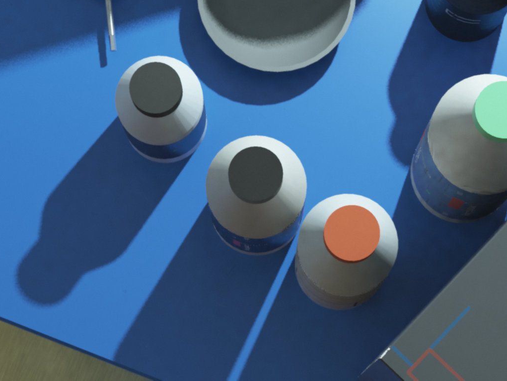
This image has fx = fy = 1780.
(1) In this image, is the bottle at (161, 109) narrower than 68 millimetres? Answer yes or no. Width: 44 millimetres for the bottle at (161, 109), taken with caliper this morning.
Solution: Yes.
